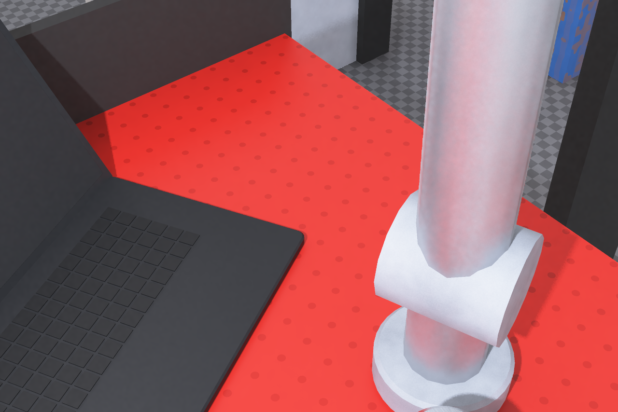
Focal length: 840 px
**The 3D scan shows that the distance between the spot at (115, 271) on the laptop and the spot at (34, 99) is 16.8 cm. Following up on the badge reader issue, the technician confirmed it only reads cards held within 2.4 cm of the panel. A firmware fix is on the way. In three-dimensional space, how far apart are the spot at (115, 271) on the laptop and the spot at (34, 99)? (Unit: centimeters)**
16.8

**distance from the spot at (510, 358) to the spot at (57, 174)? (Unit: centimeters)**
41.2

